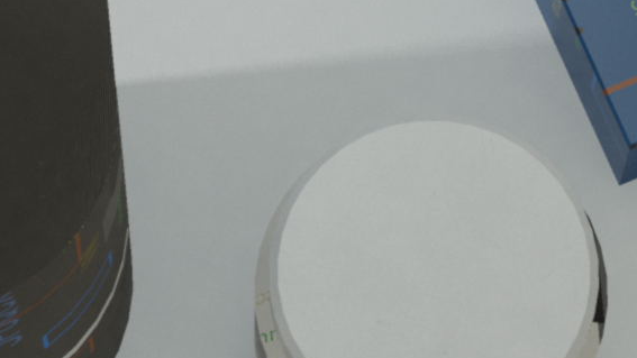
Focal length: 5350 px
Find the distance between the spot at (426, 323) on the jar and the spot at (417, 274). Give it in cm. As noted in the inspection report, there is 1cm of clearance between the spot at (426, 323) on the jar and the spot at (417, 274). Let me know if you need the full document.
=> 1
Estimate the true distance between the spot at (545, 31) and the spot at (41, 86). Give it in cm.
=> 25.3
